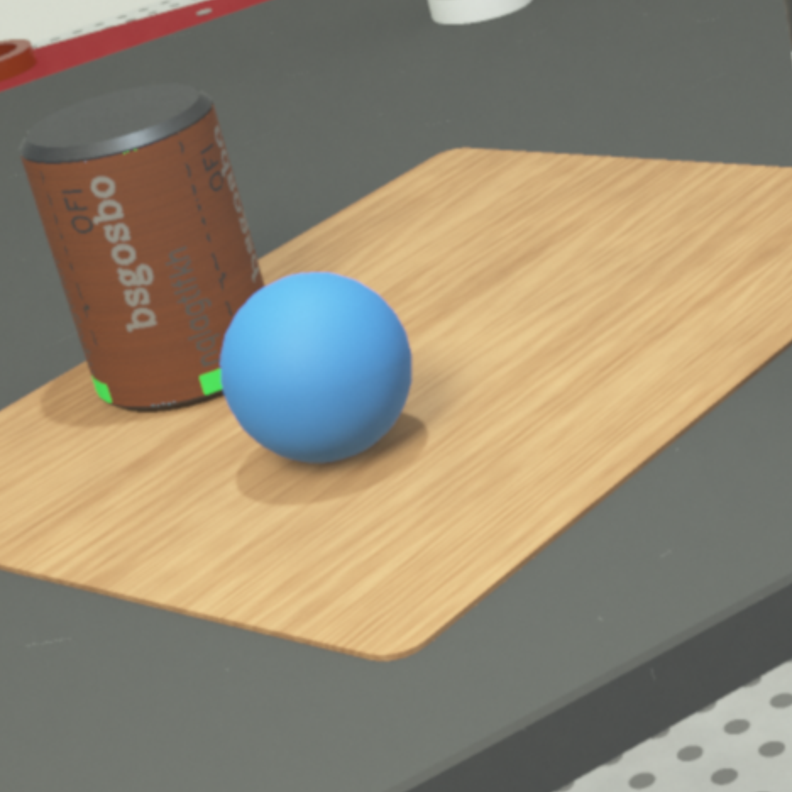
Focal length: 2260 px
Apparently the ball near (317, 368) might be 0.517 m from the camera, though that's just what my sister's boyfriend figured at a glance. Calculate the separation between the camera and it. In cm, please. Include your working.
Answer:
Actual size ~ 6.5 cm
Endpoints: (249, 435), (383, 301)
Apparent size = sqrt((383 - 249)**2 + (435 - 301)**2) = 190 px
Depth = focal length * actual size / apparent size = 2260 * 6.5 / 190 = 77.3 cm
